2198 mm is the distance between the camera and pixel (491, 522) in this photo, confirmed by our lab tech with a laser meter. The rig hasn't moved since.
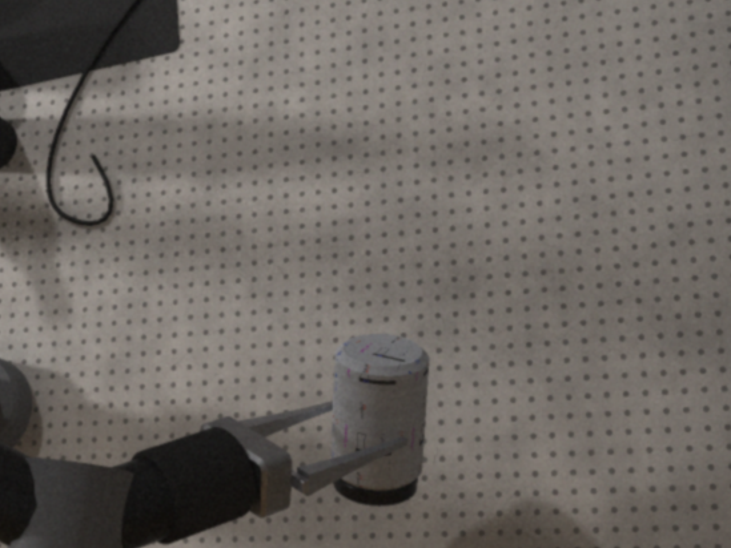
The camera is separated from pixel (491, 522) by 2198 mm.
